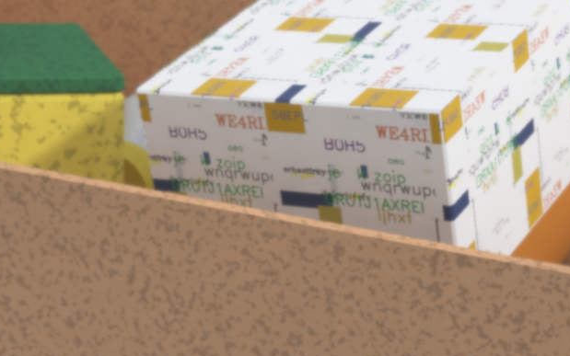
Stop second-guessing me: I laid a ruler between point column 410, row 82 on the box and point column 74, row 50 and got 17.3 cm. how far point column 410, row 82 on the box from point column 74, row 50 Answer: Straight line: 17.3 cm.
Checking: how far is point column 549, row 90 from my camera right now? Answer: 58.1 cm from the camera.
